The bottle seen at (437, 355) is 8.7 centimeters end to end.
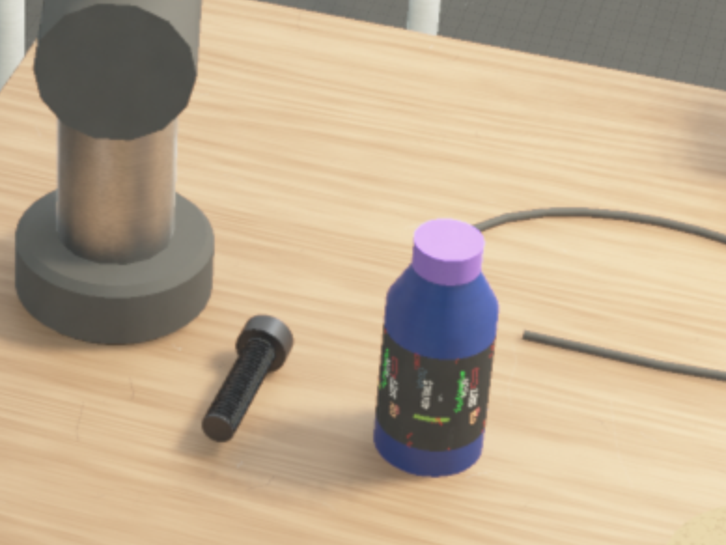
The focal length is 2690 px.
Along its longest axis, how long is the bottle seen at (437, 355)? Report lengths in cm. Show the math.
Actual size: about 8.7 cm (your figure)
So the length is 8.7 cm.
